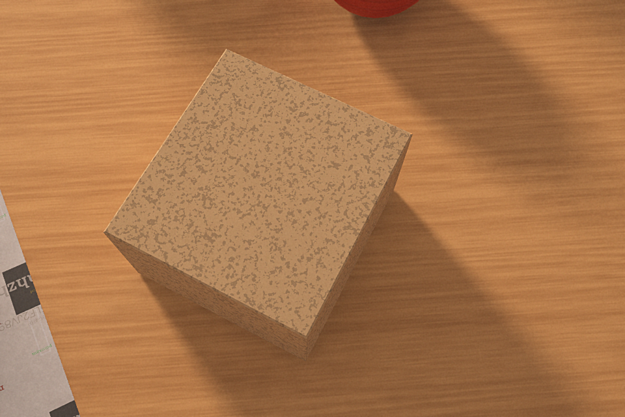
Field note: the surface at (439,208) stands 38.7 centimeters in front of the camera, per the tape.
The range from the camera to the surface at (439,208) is 38.7 centimeters.
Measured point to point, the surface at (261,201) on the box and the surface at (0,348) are 17 centimeters apart.
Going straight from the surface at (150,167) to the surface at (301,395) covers 14.3 centimeters.
